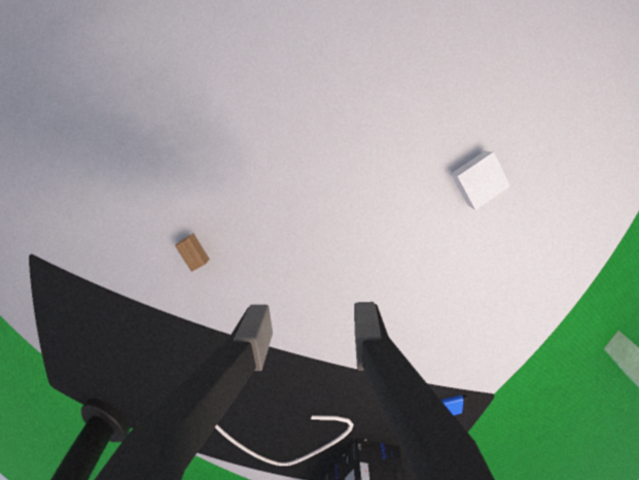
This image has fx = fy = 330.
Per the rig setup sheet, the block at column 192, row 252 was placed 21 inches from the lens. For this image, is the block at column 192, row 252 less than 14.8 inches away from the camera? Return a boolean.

false

